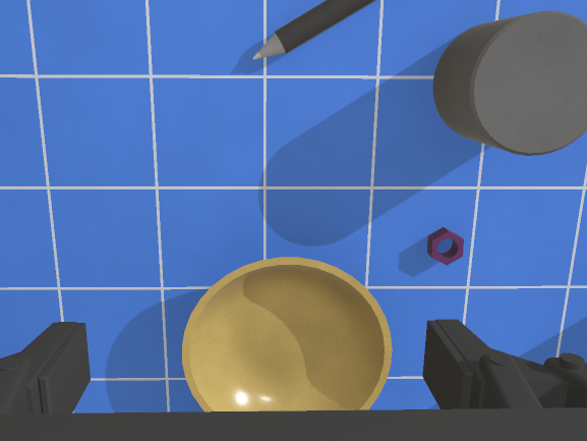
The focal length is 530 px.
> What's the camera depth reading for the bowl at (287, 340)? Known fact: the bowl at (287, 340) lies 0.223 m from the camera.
0.223 m
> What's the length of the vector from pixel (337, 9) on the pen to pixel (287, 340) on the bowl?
0.131 m
